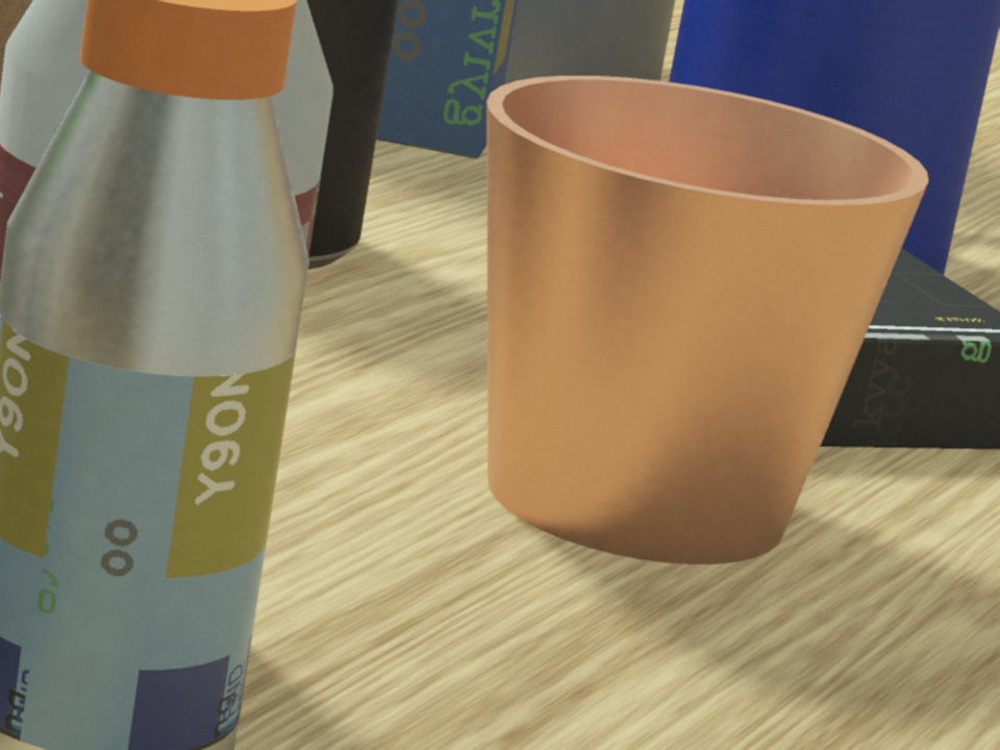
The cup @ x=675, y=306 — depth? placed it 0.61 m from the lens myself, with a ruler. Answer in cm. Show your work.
Distance: about 61.0 cm (from the question)
So the depth is 61.0 cm.
